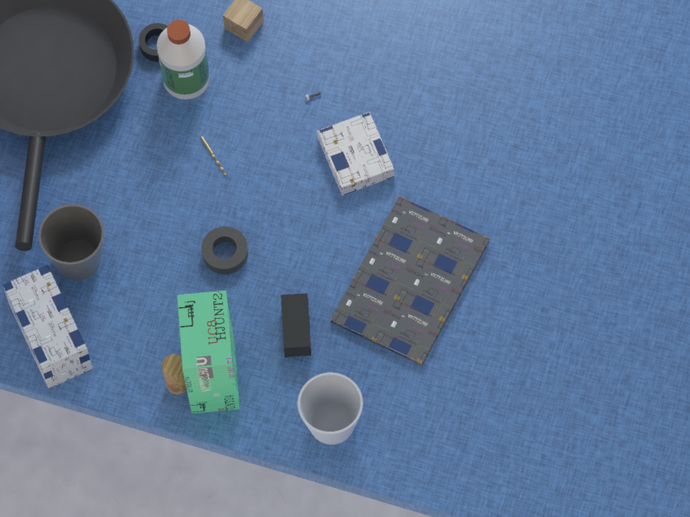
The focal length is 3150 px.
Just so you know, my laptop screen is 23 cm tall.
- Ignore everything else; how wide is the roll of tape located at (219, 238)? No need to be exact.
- 6 cm
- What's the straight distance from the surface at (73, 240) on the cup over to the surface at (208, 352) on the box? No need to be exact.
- 33 cm
